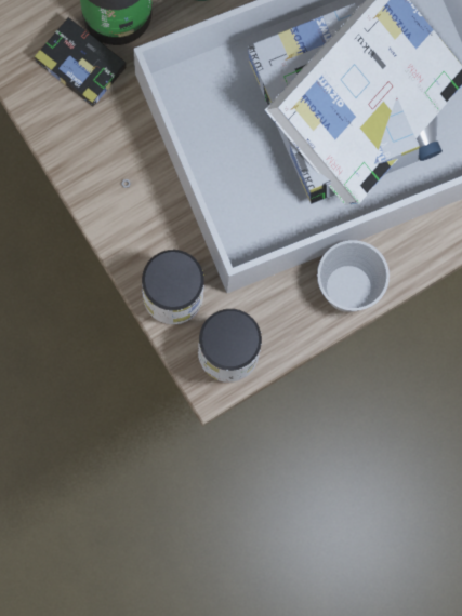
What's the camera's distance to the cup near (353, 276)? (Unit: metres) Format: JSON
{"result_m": 3.06}
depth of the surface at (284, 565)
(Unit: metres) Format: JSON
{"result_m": 3.81}
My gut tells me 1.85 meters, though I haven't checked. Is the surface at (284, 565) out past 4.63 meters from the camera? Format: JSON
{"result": false}
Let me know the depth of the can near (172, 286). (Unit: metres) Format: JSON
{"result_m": 2.94}
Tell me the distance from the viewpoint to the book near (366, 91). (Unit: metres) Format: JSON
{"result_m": 2.97}
